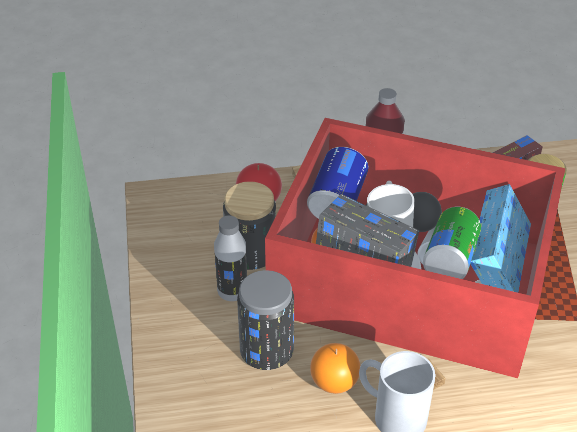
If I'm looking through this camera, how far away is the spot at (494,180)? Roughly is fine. 1.6 m.
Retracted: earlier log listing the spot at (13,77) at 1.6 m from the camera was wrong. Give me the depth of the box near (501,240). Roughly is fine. 1.5 m.
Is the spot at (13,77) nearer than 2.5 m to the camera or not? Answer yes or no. No.
